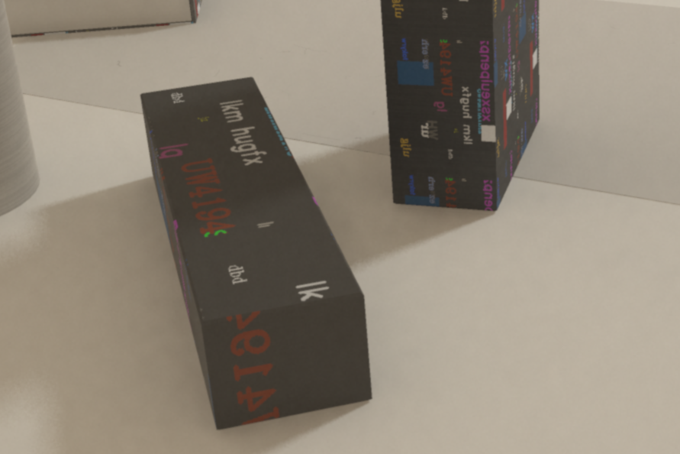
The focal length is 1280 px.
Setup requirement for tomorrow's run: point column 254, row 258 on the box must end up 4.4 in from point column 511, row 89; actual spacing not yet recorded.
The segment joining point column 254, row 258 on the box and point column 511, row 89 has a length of 5.9 in.
